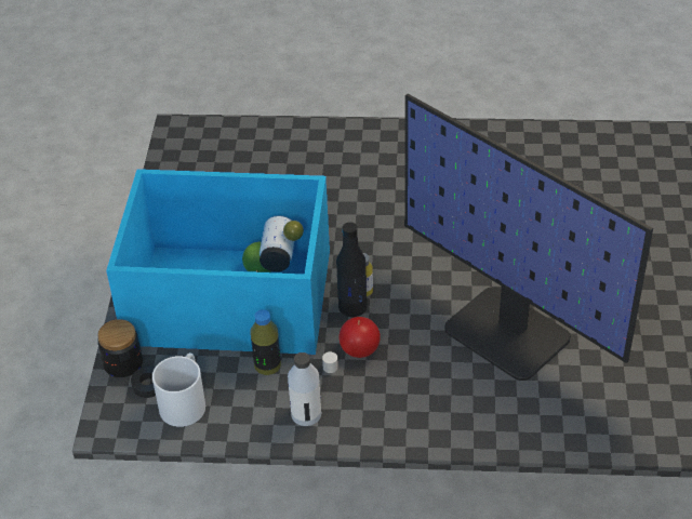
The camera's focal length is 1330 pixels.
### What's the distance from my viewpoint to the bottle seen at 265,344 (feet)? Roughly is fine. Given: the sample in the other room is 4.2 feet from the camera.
9 feet.

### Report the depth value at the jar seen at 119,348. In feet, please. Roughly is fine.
9 feet.

